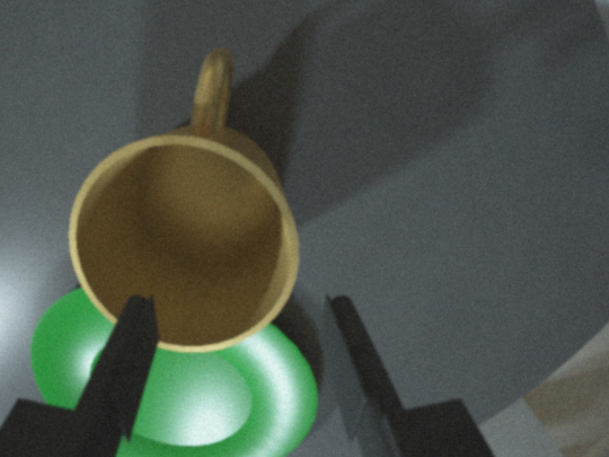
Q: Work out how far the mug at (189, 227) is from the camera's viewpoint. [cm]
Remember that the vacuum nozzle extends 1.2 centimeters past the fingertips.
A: 20 centimeters
